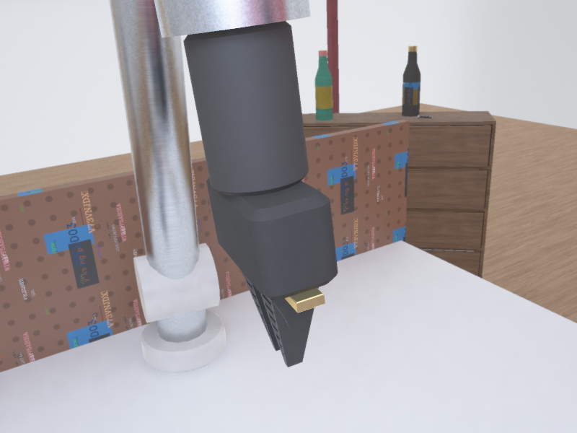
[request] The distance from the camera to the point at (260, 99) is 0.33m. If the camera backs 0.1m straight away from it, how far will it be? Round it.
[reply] 0.43m
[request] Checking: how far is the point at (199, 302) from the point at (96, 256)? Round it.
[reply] 0.24m
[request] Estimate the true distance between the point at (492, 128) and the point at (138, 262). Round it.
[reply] 1.8m
